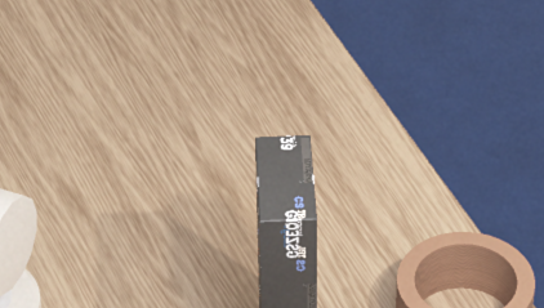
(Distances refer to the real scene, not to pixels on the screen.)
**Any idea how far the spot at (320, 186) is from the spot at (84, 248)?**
around 0.2 meters

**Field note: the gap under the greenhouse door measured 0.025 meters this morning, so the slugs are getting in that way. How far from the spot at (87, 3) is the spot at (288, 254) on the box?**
around 0.51 meters

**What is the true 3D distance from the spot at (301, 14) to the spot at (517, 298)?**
around 0.42 meters

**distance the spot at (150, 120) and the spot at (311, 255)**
around 0.36 meters

